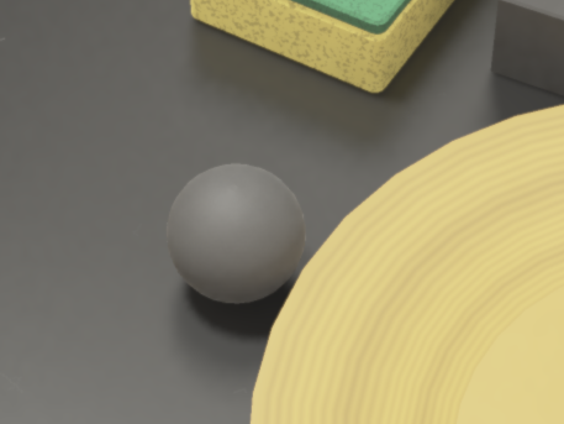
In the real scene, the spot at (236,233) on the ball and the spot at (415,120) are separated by 9.9 cm, point to point.
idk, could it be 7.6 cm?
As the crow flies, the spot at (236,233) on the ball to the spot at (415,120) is 9.9 cm.
